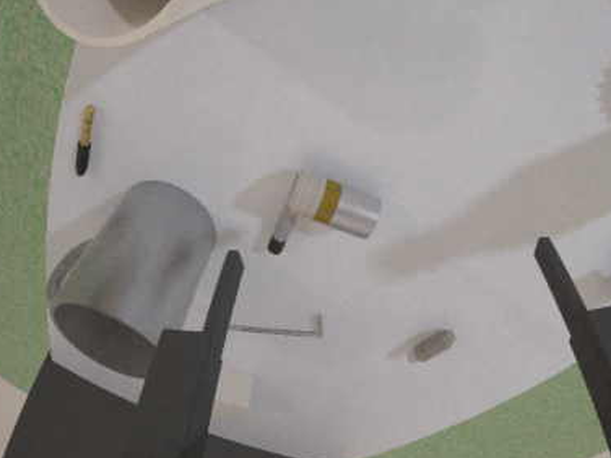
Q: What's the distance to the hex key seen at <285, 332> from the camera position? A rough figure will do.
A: 33 centimeters.
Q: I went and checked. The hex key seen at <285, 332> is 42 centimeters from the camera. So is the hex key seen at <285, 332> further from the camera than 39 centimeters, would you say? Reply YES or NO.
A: YES
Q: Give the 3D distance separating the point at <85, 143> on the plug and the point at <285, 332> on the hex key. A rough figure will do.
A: I get 28 centimeters.
